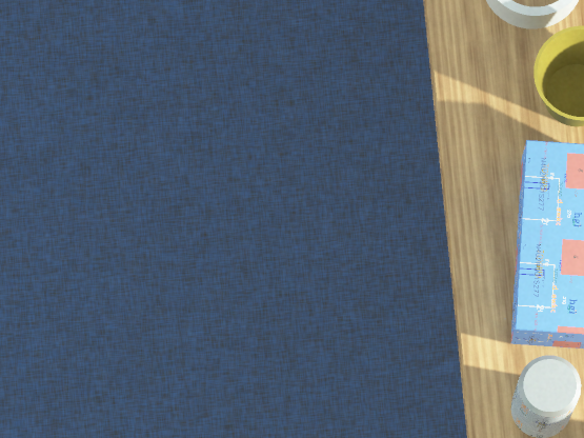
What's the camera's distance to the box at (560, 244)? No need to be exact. about 3.4 meters
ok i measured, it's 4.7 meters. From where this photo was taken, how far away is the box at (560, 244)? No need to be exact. 4.7 meters
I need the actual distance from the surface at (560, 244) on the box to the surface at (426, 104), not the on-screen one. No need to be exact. about 1.3 meters
